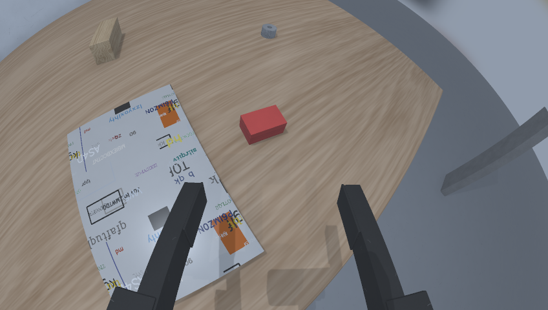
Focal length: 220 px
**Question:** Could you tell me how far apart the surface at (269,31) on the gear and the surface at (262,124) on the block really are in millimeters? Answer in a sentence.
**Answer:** Going straight from the surface at (269,31) on the gear to the surface at (262,124) on the block covers 219 mm.

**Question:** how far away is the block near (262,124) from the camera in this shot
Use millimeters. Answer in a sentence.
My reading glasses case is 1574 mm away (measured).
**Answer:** The distance from the camera to the block near (262,124) is 258 mm.

